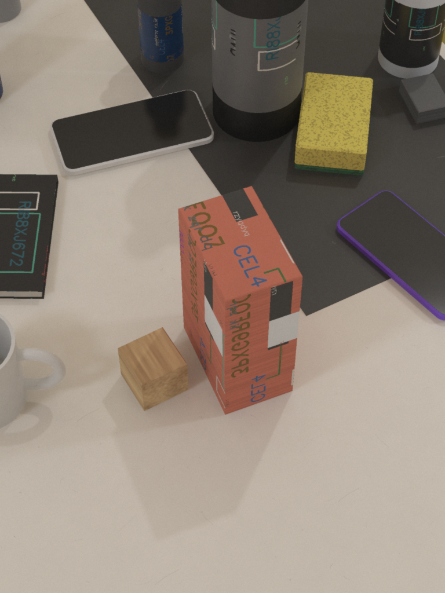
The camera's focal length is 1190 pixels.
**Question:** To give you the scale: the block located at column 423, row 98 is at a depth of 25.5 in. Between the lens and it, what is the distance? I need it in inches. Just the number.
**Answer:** 25.5

